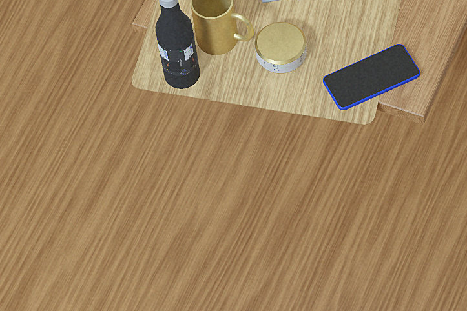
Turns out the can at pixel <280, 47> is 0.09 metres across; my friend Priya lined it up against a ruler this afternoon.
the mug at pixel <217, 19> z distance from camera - 3.42 metres
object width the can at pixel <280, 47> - 0.09 metres
